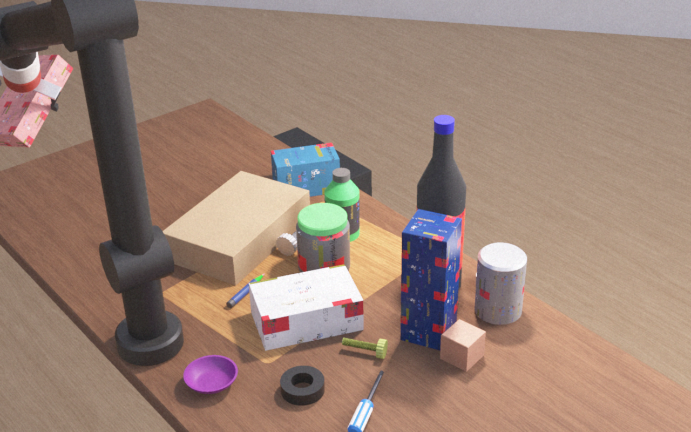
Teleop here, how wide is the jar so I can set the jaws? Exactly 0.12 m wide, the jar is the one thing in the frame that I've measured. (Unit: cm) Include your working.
Physical span ≈ 12.0 cm (your figure)
There's nothing to calculate: the width is 12.0 cm.
